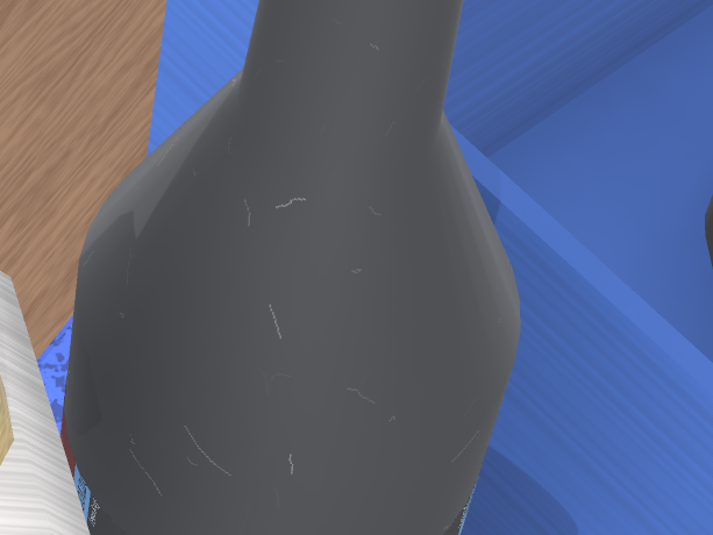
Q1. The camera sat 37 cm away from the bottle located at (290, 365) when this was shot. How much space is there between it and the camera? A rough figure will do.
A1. 37 cm from the camera.

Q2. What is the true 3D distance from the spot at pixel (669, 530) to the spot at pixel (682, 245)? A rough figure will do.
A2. 16 cm

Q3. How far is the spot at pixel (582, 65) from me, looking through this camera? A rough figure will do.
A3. 60 cm from the camera.

